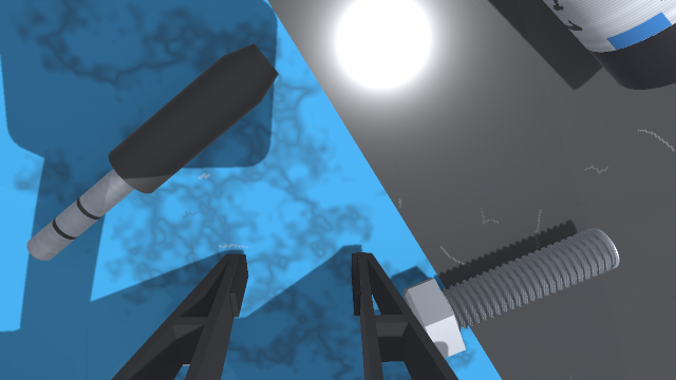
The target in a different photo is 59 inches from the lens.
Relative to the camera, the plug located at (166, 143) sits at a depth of 3.6 inches.
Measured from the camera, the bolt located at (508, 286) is 4.3 inches away.
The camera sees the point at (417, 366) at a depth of 3.4 inches.
